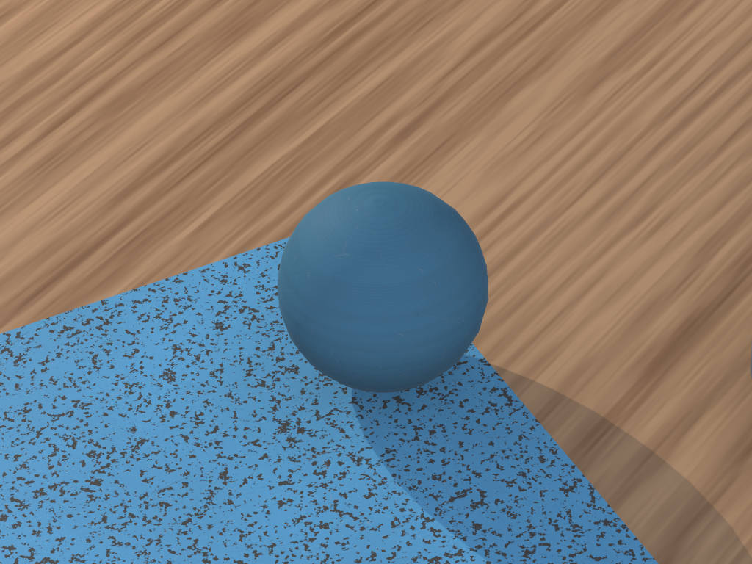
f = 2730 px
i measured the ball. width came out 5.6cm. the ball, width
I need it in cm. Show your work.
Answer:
Real size = 5.6 cm, as given
There's nothing to calculate: the width is 5.6 cm.
